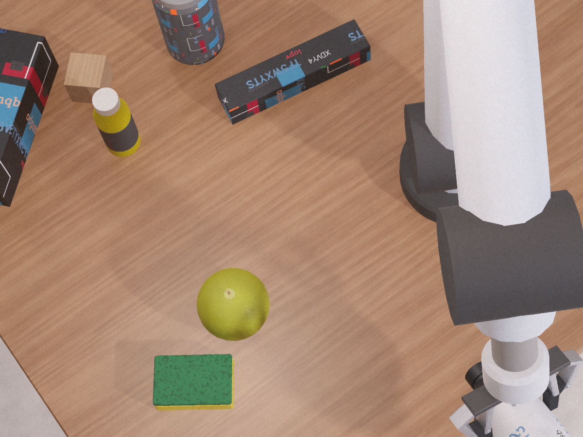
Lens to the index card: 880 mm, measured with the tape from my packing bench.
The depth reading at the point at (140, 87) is 1625 mm.
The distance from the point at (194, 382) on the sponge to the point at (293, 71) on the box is 396 mm.
